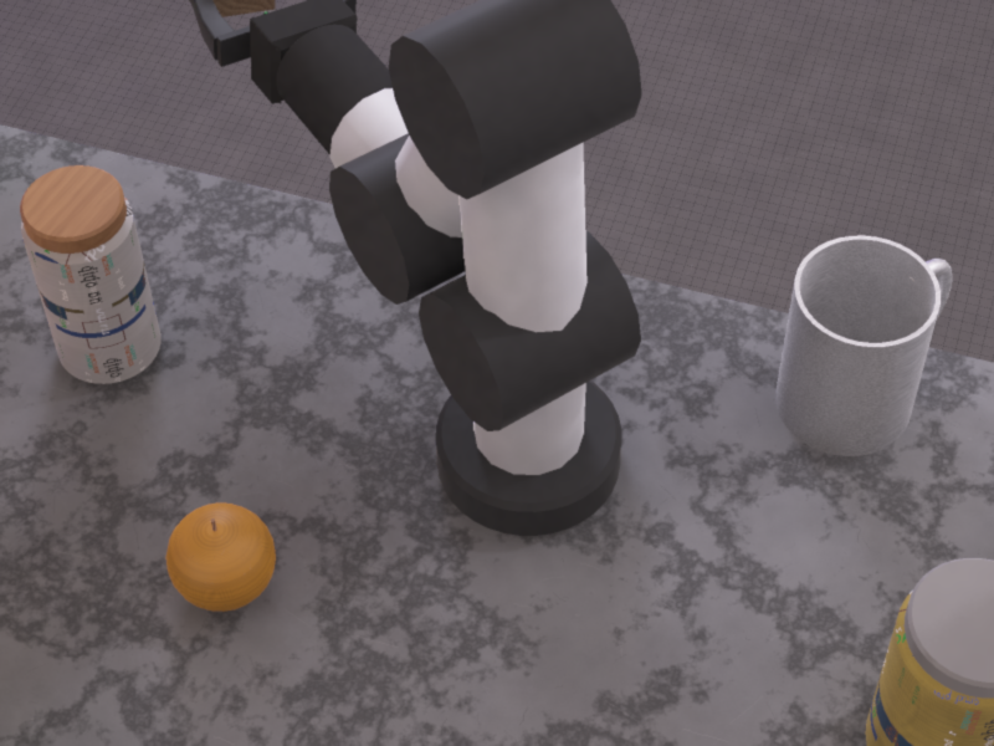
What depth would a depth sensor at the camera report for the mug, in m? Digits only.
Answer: 1.2
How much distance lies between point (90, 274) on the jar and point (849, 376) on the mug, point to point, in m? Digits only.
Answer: 0.47
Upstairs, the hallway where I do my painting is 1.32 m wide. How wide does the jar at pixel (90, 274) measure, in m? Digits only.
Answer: 0.07
